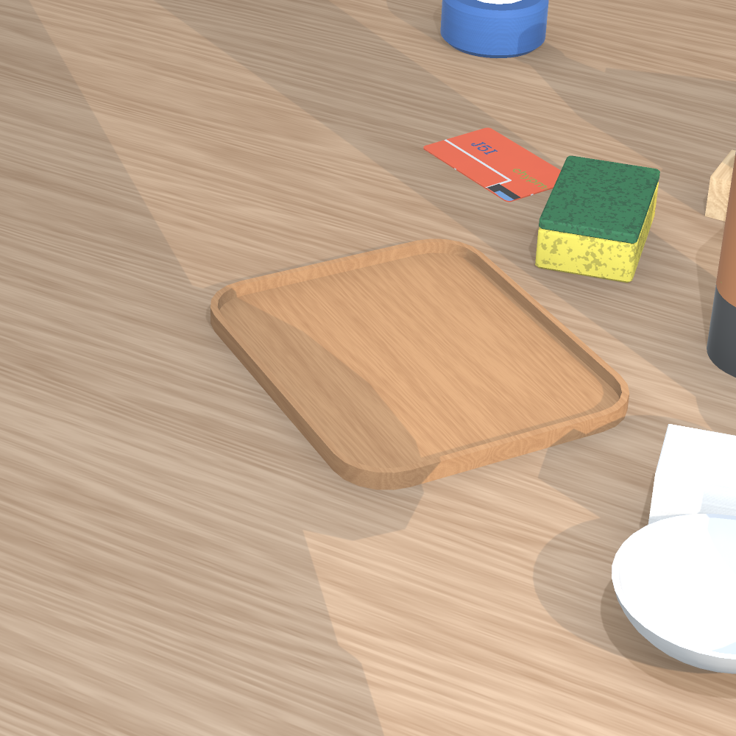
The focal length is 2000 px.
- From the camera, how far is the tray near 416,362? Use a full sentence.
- The range from the camera to the tray near 416,362 is 1036 mm.
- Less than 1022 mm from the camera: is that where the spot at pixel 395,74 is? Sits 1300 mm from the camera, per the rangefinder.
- no
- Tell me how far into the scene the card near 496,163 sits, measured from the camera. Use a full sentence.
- The depth of the card near 496,163 is 1196 mm.
